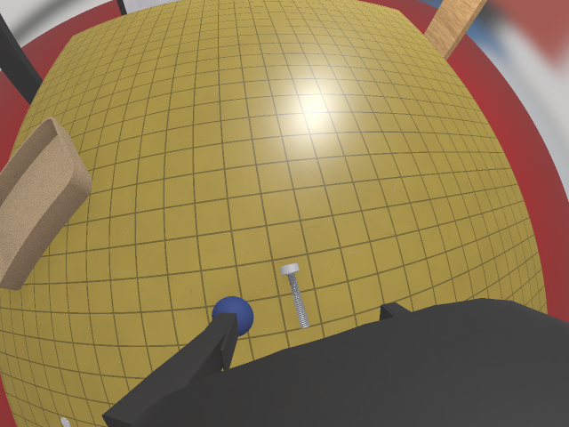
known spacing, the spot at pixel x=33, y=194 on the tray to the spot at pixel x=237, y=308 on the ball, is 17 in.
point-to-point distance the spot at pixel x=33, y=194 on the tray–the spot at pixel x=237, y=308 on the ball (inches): 17
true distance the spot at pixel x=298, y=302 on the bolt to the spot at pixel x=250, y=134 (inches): 10
